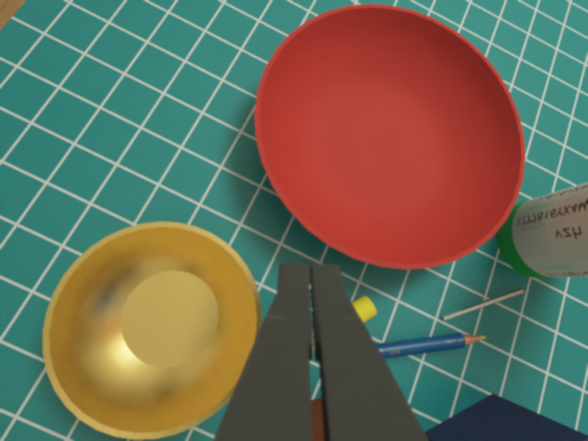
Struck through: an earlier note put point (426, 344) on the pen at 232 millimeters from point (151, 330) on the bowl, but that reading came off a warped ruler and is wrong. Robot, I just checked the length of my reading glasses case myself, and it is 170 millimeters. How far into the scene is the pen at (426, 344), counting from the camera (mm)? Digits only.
208
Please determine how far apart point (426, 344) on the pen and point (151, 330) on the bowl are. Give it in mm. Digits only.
176
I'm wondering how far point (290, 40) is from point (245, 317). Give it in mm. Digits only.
177
